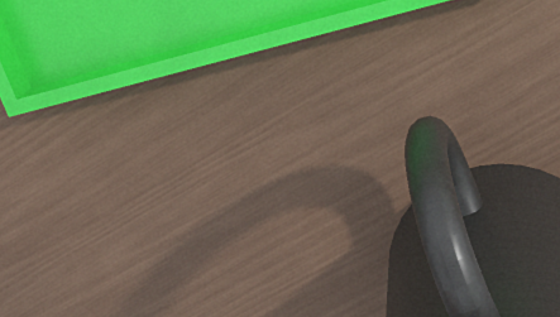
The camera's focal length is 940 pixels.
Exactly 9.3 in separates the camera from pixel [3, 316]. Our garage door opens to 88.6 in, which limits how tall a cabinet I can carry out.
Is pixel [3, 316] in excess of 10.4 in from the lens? Nope.
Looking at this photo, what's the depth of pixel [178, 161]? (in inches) 8.5 in.
